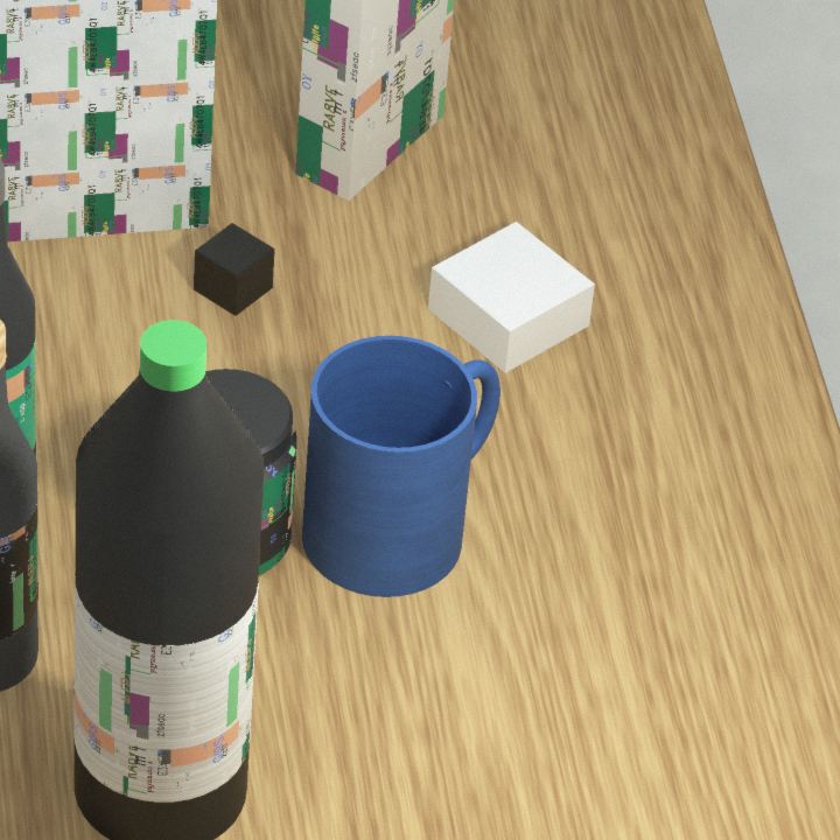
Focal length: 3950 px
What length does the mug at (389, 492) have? about 0.14m
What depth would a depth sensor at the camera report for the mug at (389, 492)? about 2.04m
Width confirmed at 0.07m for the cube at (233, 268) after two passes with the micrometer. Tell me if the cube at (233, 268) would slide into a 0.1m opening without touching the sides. yes
